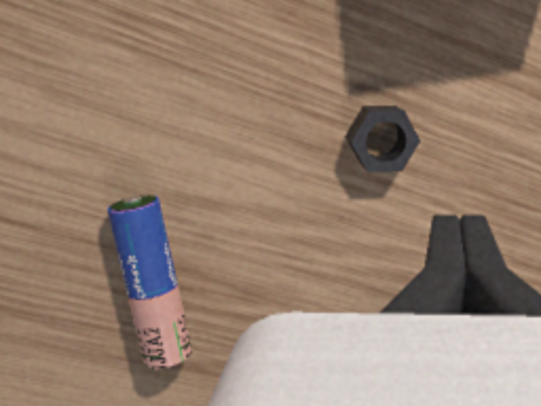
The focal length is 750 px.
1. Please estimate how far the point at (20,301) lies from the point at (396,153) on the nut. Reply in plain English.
They're about 11.9cm apart.
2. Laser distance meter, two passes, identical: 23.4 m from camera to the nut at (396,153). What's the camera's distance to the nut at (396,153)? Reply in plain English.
It looks closer to 23.4cm, so I'd double-check that 23.4 m.
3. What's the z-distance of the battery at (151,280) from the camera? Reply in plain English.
22.8cm from the camera.
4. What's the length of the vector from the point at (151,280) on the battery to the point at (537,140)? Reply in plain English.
13.2cm or so.
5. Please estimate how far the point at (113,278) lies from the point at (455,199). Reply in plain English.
~11cm
